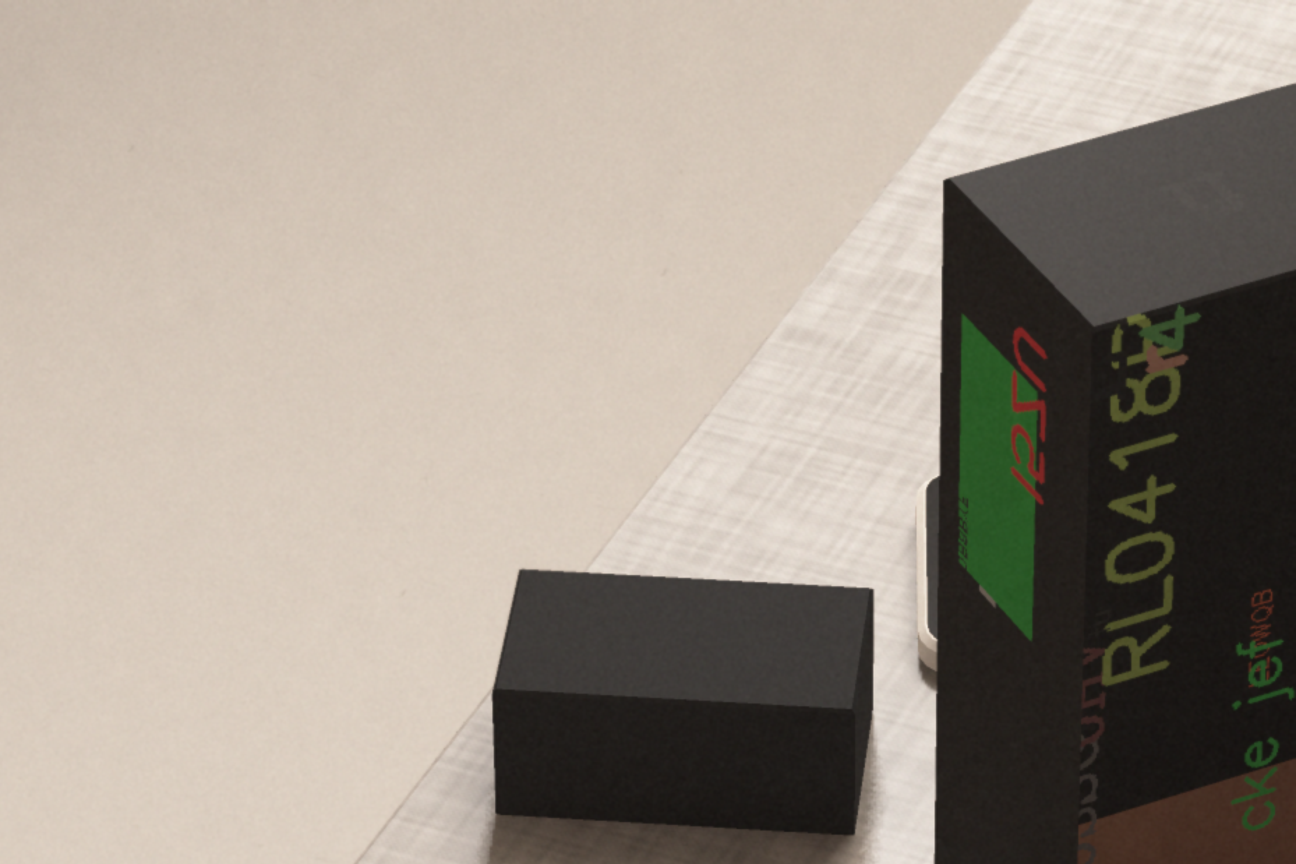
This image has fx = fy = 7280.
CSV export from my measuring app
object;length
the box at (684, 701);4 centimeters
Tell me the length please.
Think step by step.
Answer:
Real span = 4.0 cm (given)
So the length is 4.0 cm.
